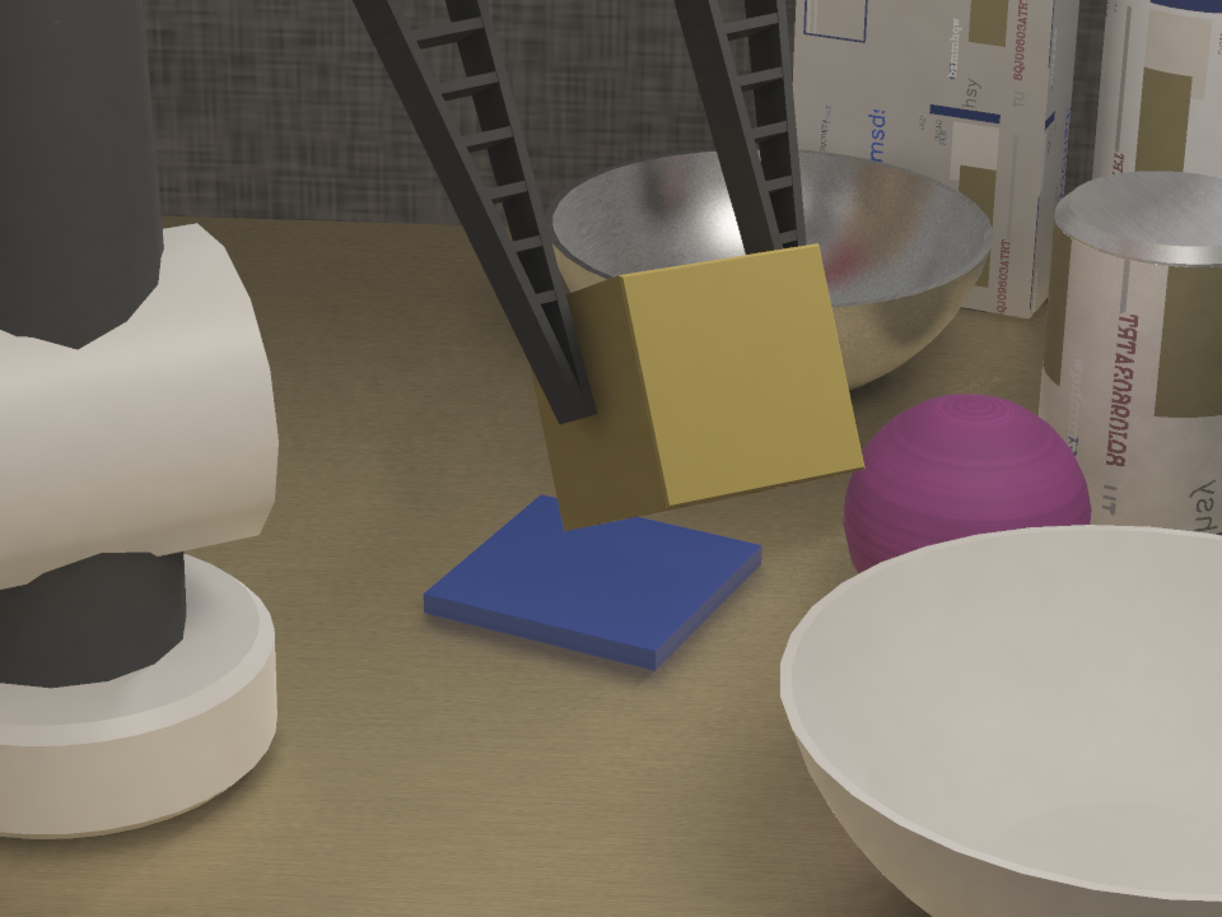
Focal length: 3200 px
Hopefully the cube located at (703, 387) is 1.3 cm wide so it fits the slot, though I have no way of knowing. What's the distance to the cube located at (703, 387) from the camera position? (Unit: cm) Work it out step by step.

Physical size ≈ 5.1 cm
Endpoints: (539, 413), (840, 353)
Size in pixels = sqrt((840 - 539)^2 + (413 - 353)^2) = 307 px
Depth = focal length * physical size / size in pixels = 3200 * 5.1 / 307 = 53.2 cm
